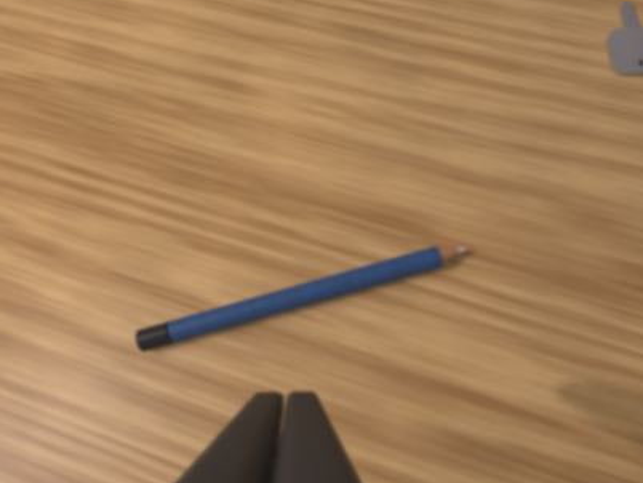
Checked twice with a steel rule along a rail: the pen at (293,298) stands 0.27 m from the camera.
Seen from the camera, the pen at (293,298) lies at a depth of 0.27 m.
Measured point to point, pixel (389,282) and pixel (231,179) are 0.109 m apart.
